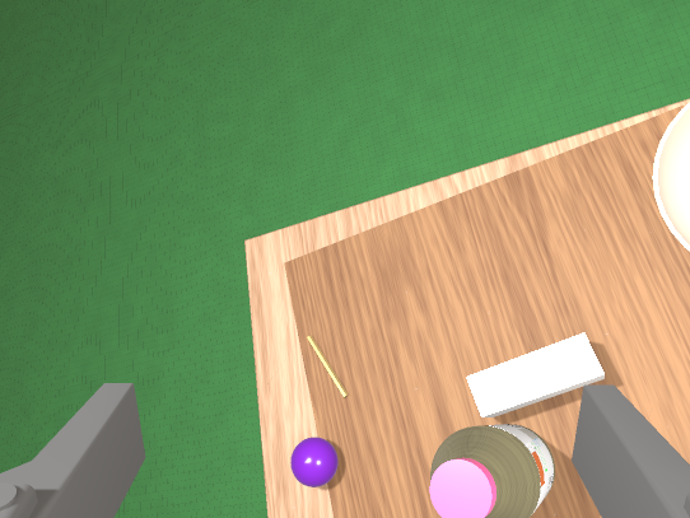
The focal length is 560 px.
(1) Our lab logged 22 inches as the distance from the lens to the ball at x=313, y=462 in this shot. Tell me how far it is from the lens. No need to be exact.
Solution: Depth: 22 inches.
